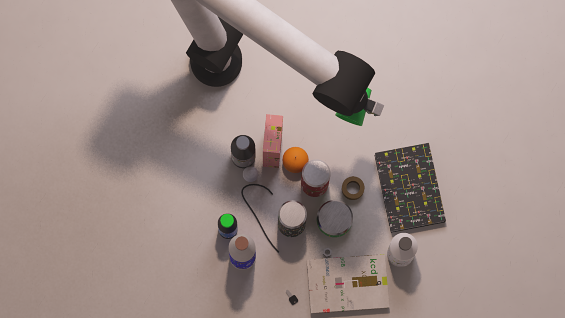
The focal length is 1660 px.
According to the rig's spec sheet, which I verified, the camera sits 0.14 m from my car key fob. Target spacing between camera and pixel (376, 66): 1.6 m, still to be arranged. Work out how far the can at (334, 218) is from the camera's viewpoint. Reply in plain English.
The range from the camera to the can at (334, 218) is 3.88 m.
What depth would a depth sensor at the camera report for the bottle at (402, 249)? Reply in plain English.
The camera sees the bottle at (402, 249) at a depth of 3.77 m.
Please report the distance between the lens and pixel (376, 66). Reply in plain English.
Along the camera's viewing axis, pixel (376, 66) is 4 m out.
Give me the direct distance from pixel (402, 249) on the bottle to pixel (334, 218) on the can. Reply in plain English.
The distance from pixel (402, 249) on the bottle to pixel (334, 218) on the can is 0.2 m.
